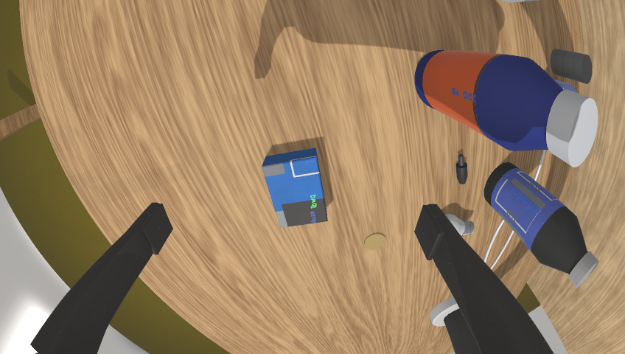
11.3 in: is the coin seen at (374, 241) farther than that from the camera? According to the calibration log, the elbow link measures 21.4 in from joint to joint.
No
